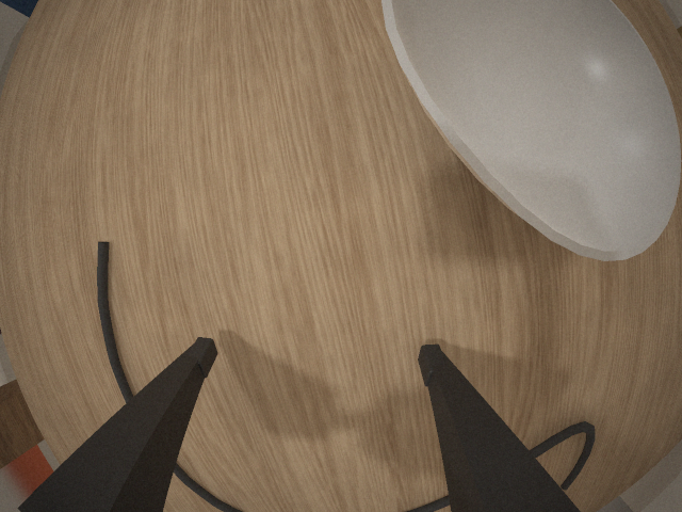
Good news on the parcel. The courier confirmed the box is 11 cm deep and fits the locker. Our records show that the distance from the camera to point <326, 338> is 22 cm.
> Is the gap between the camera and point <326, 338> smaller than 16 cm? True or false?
False.
